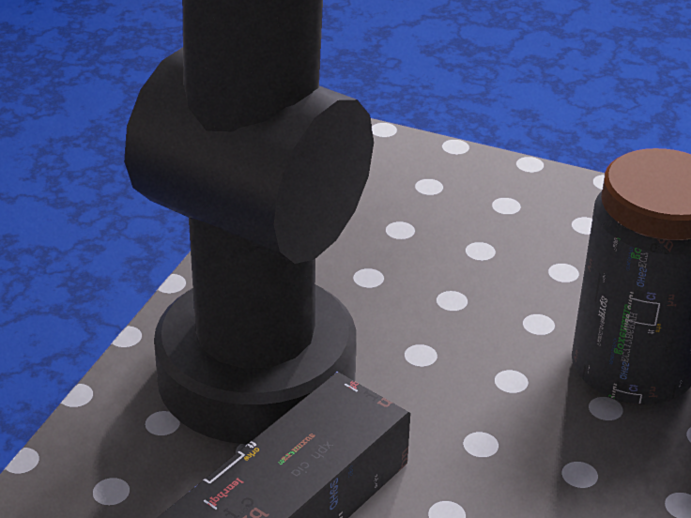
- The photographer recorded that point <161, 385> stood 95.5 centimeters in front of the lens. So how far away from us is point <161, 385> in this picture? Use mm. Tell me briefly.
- 955 millimetres from the camera.
